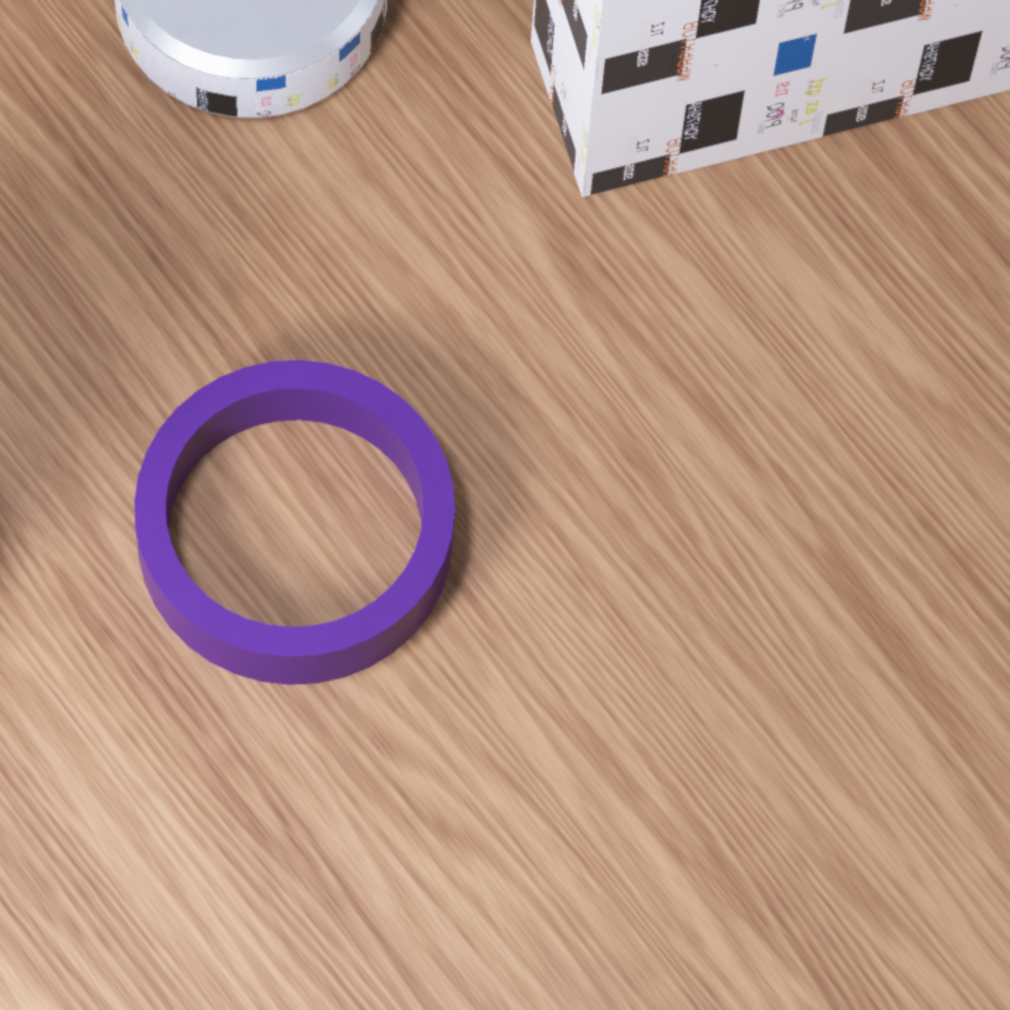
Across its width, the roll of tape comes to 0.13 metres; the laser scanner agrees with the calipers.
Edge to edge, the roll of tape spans 0.13 metres.
